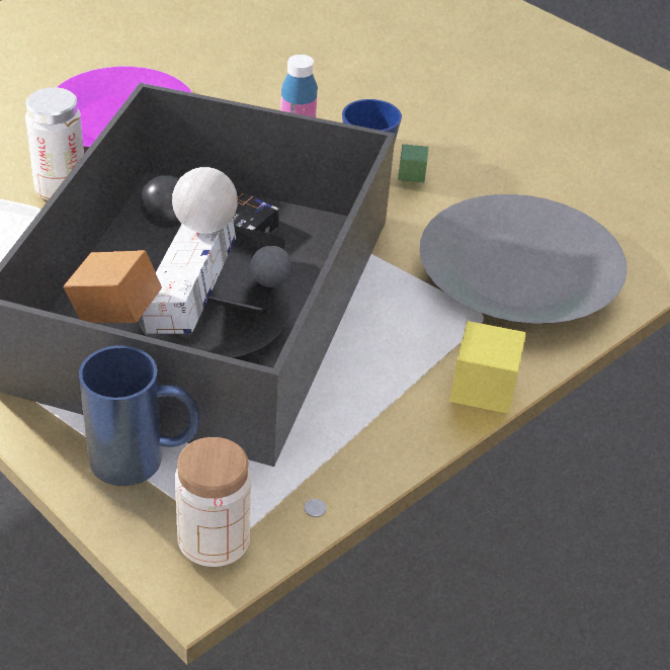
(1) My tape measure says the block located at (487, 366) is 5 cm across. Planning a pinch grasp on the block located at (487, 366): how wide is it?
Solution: 5 cm
